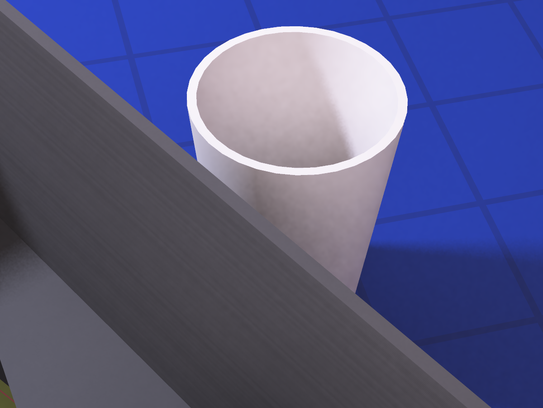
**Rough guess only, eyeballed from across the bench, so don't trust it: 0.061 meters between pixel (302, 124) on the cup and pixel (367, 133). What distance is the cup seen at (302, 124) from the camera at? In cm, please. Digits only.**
44.8

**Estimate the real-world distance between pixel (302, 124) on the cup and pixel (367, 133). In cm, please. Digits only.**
2.7

